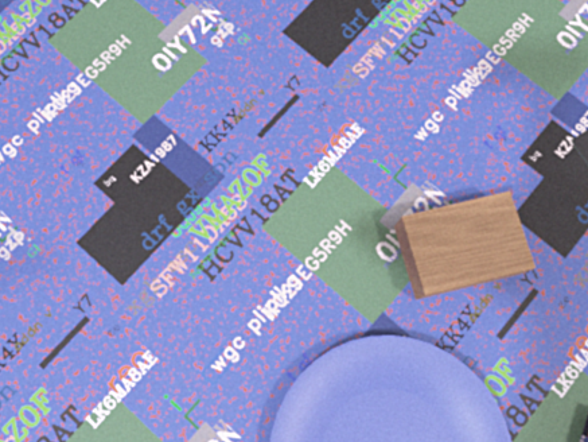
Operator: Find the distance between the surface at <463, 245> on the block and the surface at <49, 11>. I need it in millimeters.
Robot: 369mm
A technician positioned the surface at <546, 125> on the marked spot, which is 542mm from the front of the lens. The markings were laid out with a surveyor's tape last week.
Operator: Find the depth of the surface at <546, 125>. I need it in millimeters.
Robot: 542mm
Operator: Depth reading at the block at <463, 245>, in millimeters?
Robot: 483mm
